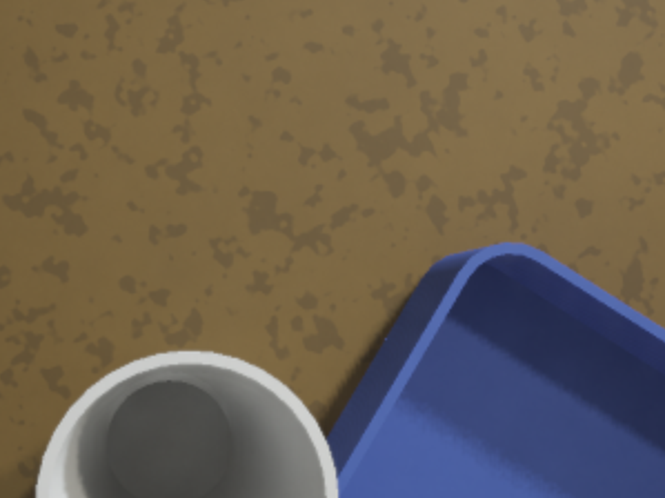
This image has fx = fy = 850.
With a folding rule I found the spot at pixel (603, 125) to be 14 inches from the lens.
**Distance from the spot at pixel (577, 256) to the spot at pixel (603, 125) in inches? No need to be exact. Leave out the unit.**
2

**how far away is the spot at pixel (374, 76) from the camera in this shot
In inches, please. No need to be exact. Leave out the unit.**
13

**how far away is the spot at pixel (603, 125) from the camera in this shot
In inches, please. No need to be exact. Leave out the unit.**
14

